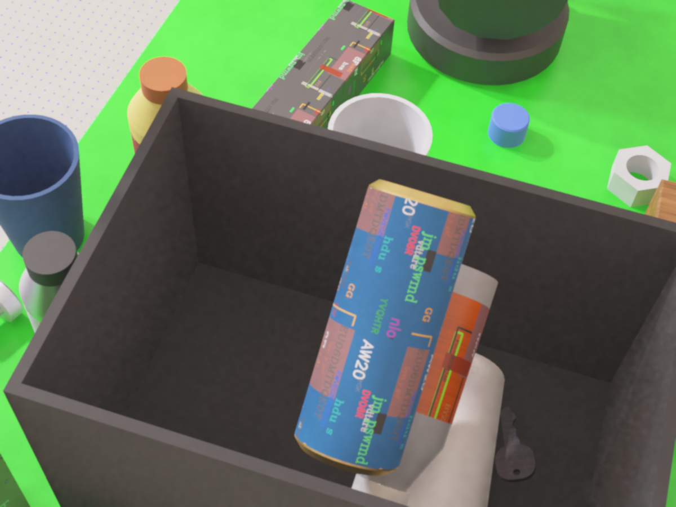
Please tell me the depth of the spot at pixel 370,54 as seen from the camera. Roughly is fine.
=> Its depth is about 80 centimetres.
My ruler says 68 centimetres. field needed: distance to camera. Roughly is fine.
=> It's 68 centimetres away.
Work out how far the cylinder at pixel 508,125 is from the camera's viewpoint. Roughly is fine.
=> 66 centimetres.
